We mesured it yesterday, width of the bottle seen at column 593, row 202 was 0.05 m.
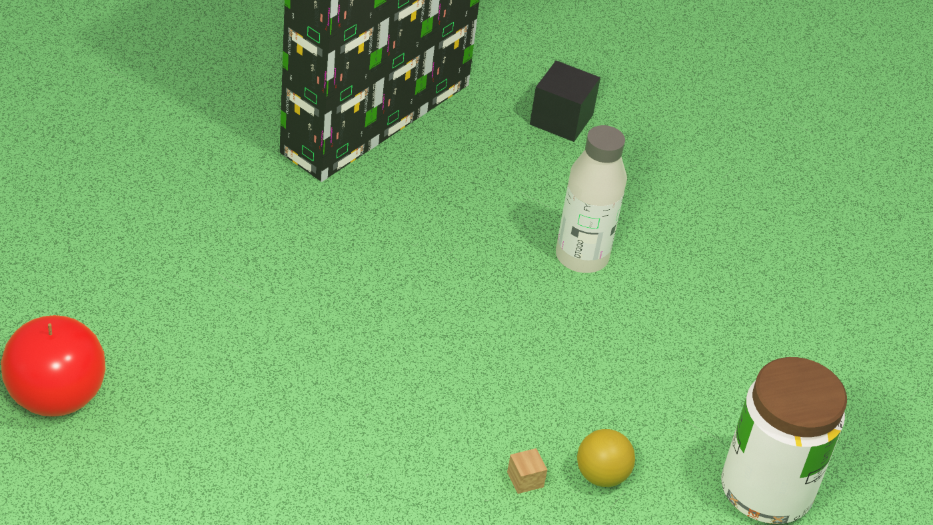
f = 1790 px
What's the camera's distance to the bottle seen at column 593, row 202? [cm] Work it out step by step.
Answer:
Real size = 5.0 cm, as given
Endpoints: (566, 193), (621, 204)
Size in the image = √((621 − 566)² + (204 − 193)²) = 56 px
Distance = focal length × real size / size in the image = 1790 × 5.0 / 56 = 159.8 cm
